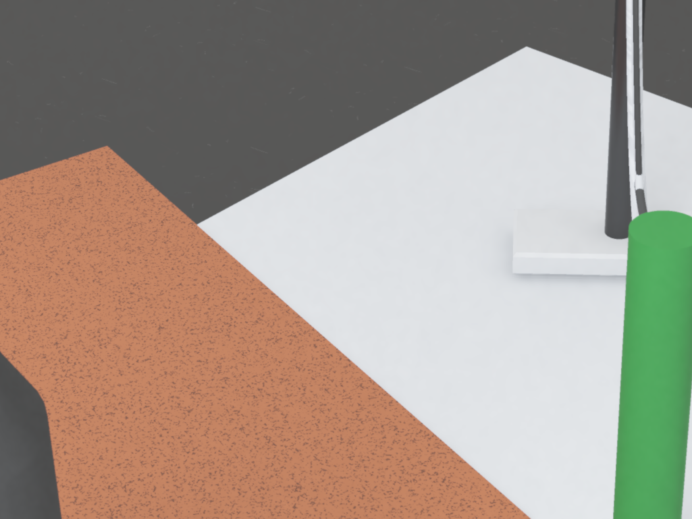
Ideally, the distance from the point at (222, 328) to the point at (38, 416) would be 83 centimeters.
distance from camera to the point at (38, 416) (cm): 66
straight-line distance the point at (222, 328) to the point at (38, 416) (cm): 46
